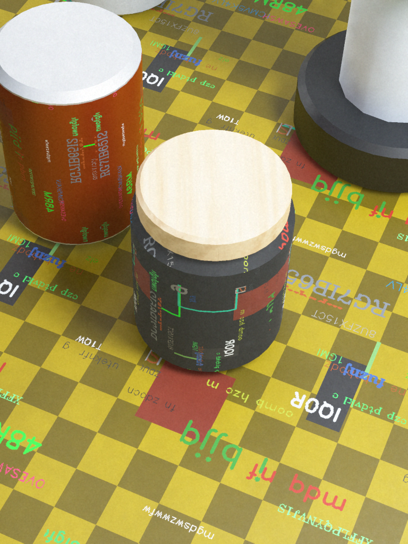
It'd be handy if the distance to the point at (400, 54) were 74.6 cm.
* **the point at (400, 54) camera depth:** 57.1 cm.
